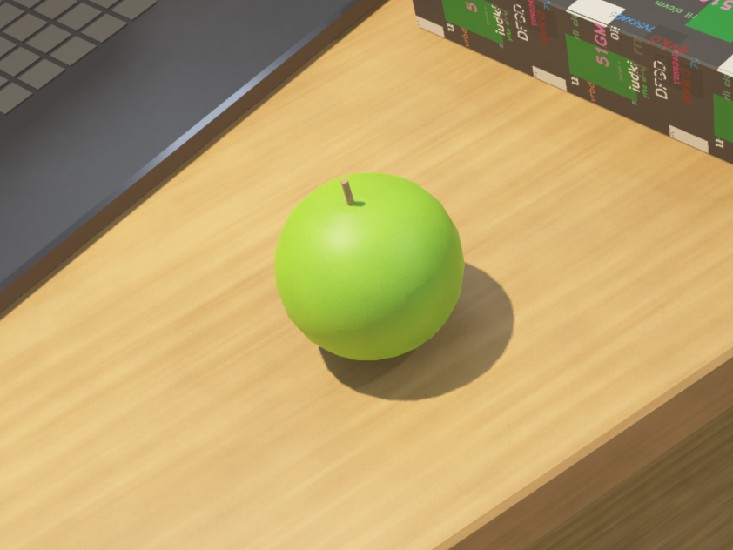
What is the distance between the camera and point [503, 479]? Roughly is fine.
17 inches
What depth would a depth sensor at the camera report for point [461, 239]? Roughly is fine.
20 inches
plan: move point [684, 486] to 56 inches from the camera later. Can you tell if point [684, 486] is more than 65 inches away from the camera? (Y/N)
N
